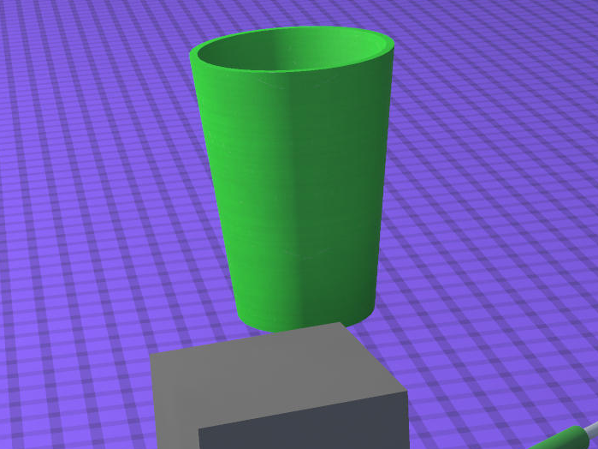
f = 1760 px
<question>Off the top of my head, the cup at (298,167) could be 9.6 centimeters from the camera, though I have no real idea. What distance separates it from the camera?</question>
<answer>62.9 centimeters.</answer>
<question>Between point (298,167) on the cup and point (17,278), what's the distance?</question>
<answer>16.3 centimeters.</answer>
